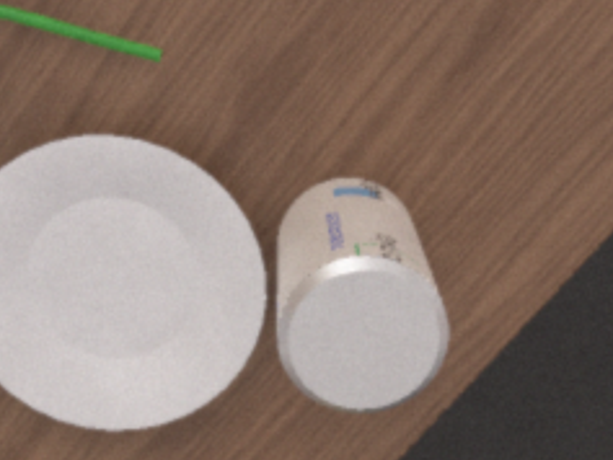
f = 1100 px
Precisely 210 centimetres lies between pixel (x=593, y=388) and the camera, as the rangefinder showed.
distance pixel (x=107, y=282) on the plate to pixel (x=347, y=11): 22 centimetres
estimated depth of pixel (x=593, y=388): 210 centimetres
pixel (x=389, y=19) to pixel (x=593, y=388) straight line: 158 centimetres
